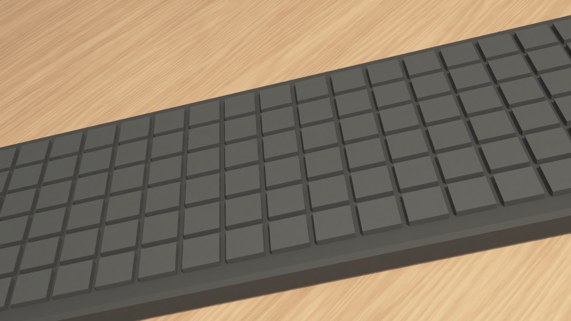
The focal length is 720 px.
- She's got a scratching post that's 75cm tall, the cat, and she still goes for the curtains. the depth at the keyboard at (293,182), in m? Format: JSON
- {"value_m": 0.323}
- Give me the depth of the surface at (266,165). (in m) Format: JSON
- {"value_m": 0.334}
